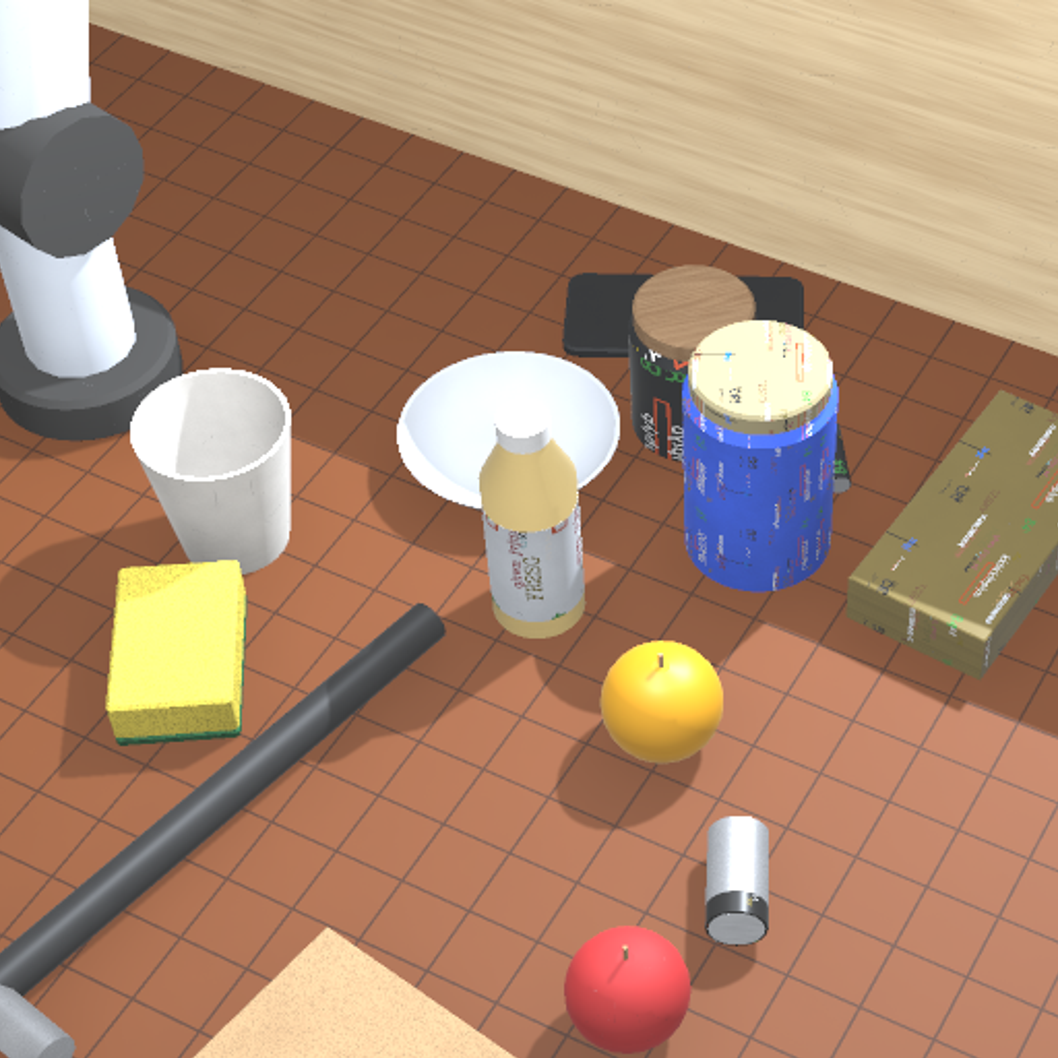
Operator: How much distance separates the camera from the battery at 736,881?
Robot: 1.24 m.
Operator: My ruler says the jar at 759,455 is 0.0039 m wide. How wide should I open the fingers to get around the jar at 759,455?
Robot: That 0.0039 m doesn't fit this picture. I'd estimate 0.08 m.
